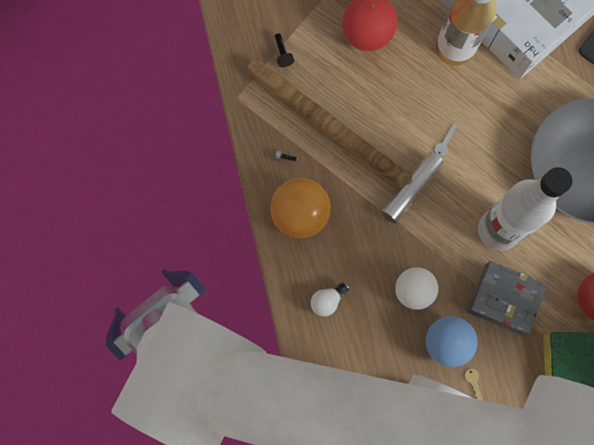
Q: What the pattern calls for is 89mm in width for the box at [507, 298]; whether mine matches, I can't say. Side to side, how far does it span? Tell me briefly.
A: Measured across, the box at [507, 298] comes to 86mm.
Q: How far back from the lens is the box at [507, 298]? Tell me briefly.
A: Measured from the camera, the box at [507, 298] is 1020mm away.
